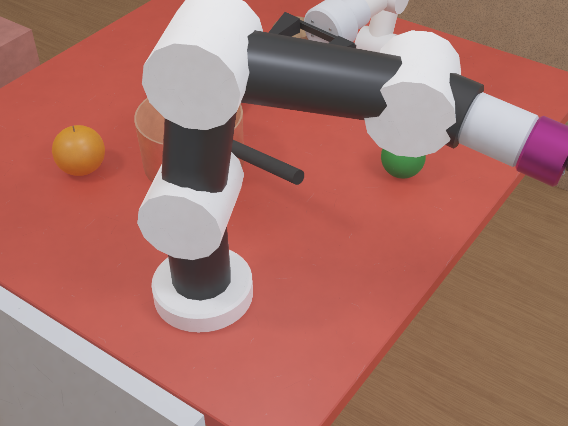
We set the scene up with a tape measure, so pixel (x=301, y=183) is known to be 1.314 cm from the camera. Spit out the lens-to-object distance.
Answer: That 1.314 cm doesn't fit this picture. I'd estimate 1.314 metres.
